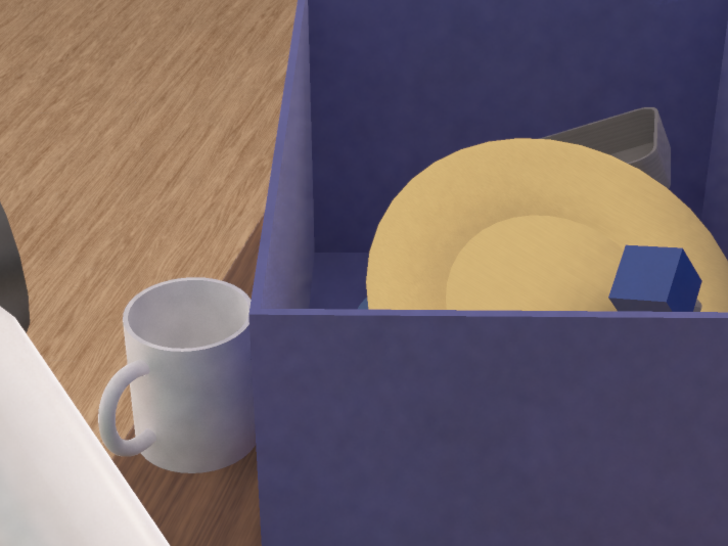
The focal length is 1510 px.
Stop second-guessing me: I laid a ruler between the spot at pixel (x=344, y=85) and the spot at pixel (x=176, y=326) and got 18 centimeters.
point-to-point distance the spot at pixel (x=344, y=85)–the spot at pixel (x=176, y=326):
18 centimeters.
